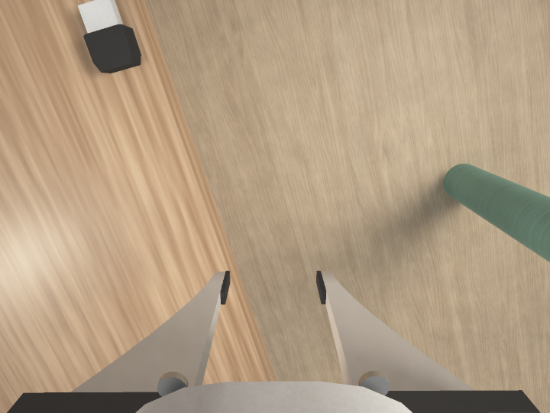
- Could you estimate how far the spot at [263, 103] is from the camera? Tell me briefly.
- 87.2 cm, roughly.
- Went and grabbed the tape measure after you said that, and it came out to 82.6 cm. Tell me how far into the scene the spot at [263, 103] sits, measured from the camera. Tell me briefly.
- The stated value is 82.6 cm.
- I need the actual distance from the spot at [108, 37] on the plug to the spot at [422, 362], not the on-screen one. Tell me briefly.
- It comes to 21.6 cm.
